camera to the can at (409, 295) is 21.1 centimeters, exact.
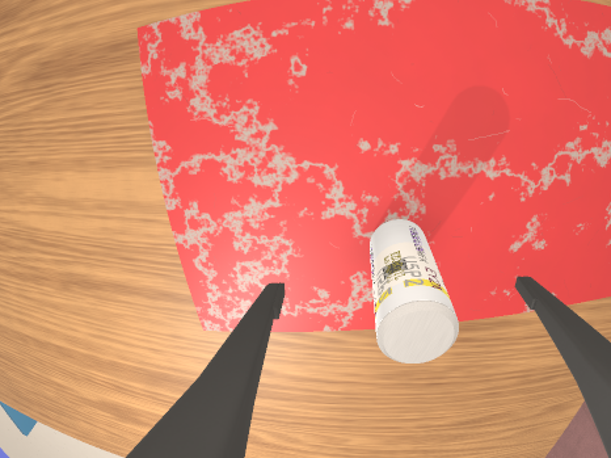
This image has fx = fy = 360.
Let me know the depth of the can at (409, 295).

21.1 centimeters.

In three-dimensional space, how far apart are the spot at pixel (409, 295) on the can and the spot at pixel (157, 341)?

36.2 centimeters.

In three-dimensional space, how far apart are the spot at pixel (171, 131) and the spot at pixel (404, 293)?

25.1 centimeters.

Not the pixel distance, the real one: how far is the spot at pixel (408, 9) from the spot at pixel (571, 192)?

23.7 centimeters.

